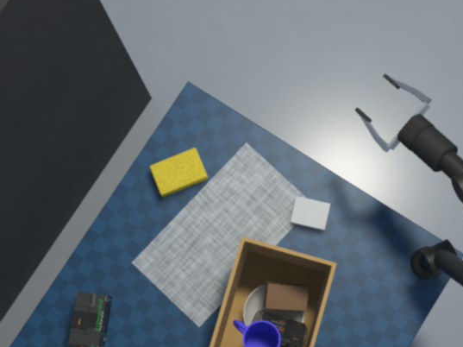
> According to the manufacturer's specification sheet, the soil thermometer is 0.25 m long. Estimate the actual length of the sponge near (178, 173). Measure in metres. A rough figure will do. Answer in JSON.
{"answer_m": 0.1}
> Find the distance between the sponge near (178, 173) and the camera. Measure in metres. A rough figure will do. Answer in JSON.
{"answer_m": 2}
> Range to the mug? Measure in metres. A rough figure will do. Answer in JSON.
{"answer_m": 1.9}
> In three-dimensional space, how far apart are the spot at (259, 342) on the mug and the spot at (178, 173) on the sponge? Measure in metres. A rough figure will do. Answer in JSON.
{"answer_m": 0.4}
